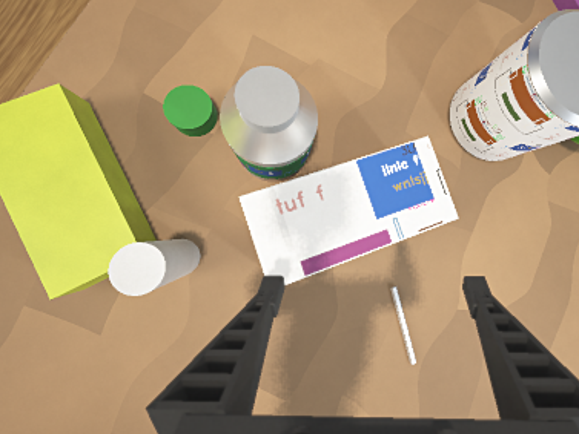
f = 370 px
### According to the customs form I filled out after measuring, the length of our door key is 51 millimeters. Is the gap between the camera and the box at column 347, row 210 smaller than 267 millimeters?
Yes.

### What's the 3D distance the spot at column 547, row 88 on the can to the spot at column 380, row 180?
106 millimeters.

